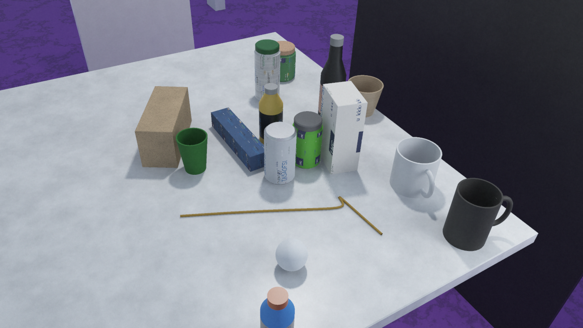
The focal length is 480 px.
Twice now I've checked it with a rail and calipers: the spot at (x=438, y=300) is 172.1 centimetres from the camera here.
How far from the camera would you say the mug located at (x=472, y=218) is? About 83.5 centimetres.
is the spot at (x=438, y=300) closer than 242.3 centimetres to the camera Yes.
